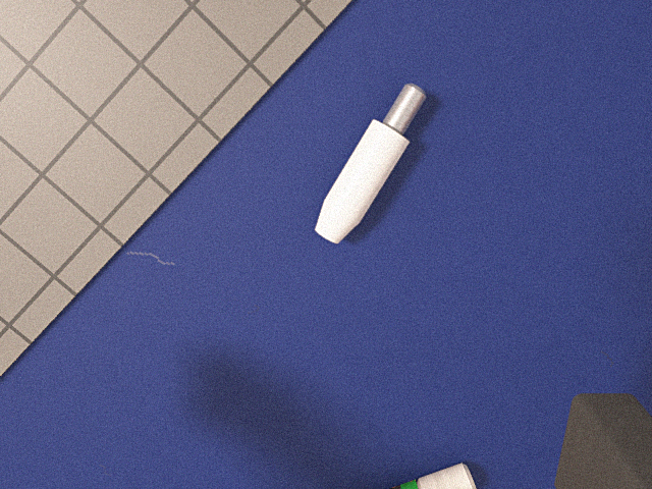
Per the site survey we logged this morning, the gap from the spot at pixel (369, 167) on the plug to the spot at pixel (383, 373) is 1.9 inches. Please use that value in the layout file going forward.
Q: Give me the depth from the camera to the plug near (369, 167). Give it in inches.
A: The z-distance from the camera to the plug near (369, 167) is 4.1 inches.
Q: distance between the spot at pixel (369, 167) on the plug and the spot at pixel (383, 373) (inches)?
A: A string stretched from the spot at pixel (369, 167) on the plug to the spot at pixel (383, 373) would measure 1.9 inches.
